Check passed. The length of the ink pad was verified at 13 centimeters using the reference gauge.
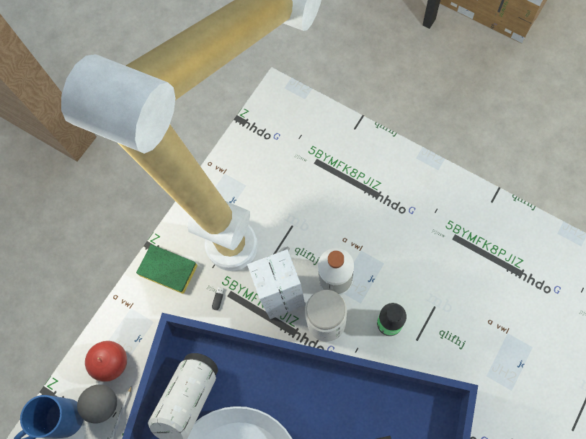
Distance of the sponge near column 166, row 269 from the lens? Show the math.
Actual size ~ 10.4 cm
Edges: (143, 259), (190, 278)
Apparent size = sqrt((190 - 143)**2 + (278 - 259)**2) = 51 px
Focal length ~ 670 px
Distance from the camera = focal length * actual size / apparent size = 670 * 10.4 / 51 = 136.6 cm
